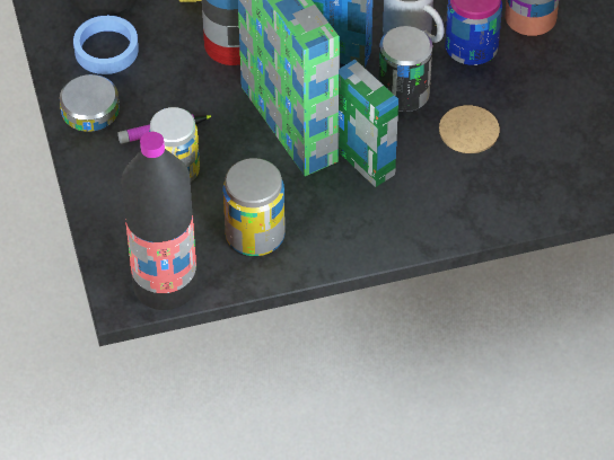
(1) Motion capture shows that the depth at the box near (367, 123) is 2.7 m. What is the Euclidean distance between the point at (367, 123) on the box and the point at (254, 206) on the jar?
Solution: 0.2 m
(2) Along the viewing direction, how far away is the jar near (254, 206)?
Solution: 2.6 m
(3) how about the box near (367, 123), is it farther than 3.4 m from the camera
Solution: no
